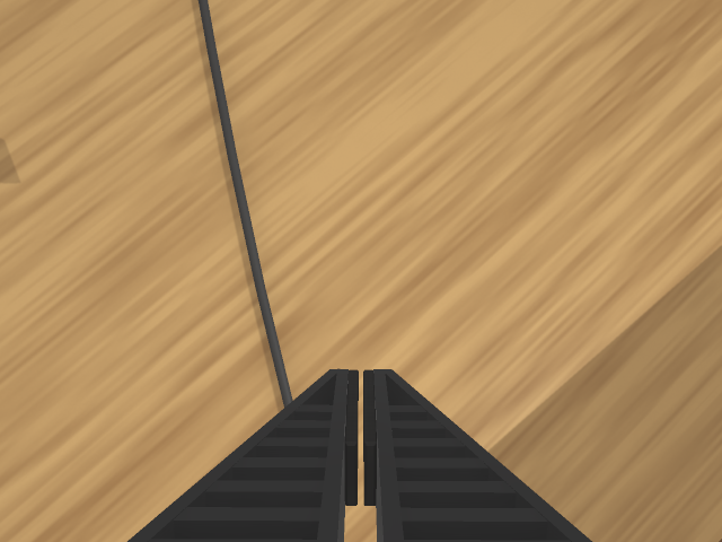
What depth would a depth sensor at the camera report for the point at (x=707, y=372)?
The distance from the camera to the point at (x=707, y=372) is 236 mm.
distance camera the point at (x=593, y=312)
The z-distance from the camera to the point at (x=593, y=312) is 233 mm.
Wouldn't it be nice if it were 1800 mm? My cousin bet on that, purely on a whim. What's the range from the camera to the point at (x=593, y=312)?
The point at (x=593, y=312) is at a depth of 233 mm.
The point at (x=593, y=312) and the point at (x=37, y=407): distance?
Between the point at (x=593, y=312) and the point at (x=37, y=407), the distance is 230 mm.
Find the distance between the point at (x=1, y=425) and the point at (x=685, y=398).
Going straight from the point at (x=1, y=425) to the point at (x=685, y=398) covers 280 mm.
